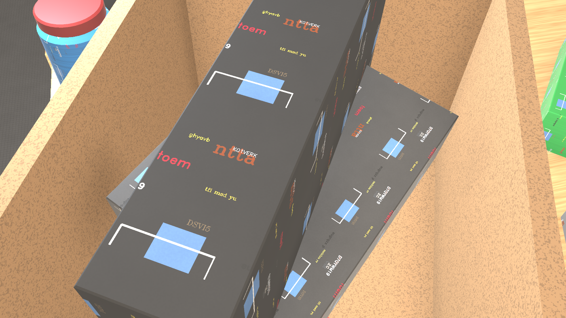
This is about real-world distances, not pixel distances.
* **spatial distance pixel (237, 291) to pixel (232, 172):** 5 centimetres.
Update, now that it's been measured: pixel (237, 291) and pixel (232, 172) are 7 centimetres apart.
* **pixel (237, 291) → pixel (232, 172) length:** 7 centimetres.
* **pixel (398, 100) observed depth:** 54 centimetres.
